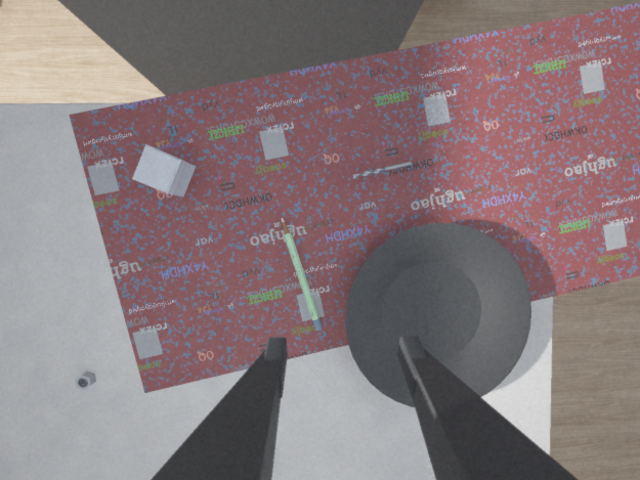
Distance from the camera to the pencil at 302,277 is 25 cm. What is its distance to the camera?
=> 25 cm
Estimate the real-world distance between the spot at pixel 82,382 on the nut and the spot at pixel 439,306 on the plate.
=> 34.9 cm
